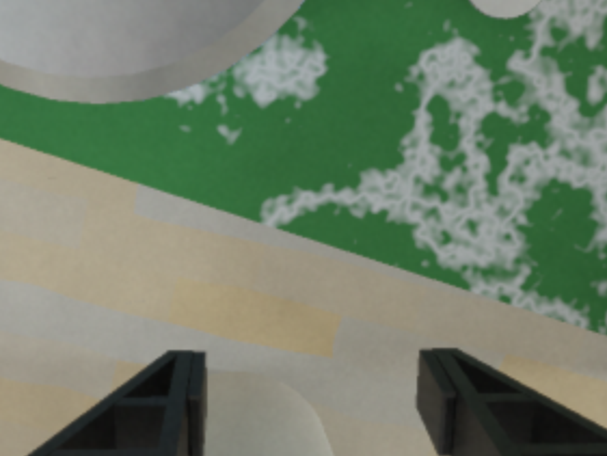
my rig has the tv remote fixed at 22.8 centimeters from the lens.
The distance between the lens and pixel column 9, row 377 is 24 centimeters.
